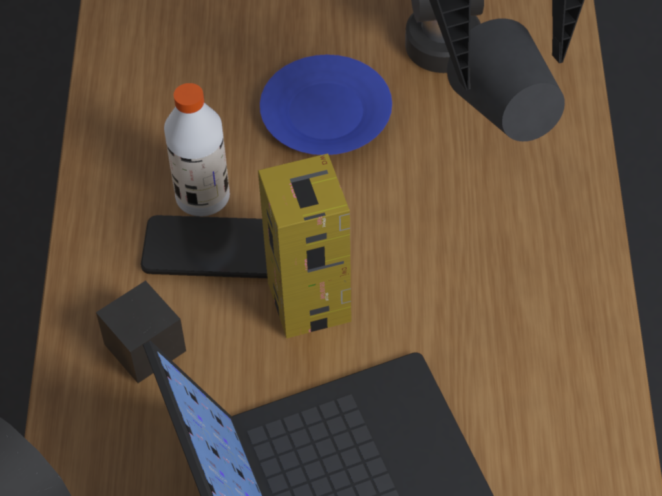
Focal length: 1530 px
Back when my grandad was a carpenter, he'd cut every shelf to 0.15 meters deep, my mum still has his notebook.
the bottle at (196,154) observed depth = 1.6 meters
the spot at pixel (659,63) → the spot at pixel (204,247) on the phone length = 1.4 meters
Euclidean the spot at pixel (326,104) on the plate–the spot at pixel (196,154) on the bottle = 0.2 meters
